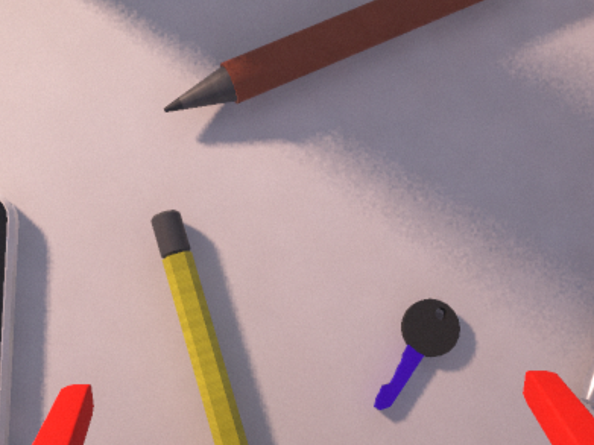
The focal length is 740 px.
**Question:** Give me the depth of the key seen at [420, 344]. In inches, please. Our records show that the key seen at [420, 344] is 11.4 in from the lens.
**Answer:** 11.4 in

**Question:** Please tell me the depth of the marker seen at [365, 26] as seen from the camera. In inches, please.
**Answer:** 11.8 in

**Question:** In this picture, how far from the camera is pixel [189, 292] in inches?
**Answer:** 10.9 in

